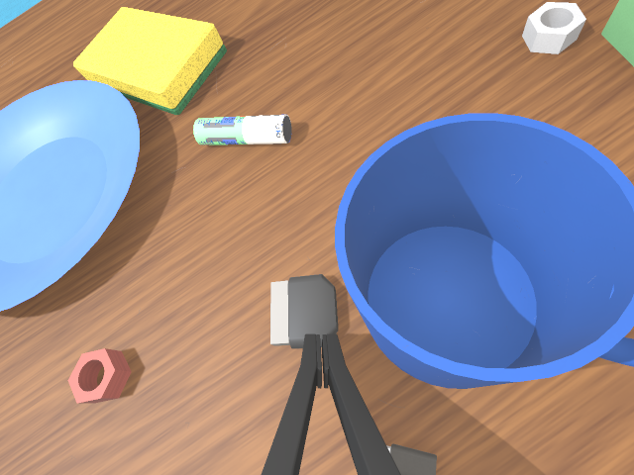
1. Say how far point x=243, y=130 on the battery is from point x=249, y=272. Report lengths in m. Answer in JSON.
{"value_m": 0.094}
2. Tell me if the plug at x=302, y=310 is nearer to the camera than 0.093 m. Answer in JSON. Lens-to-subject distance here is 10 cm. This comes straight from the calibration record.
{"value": false}
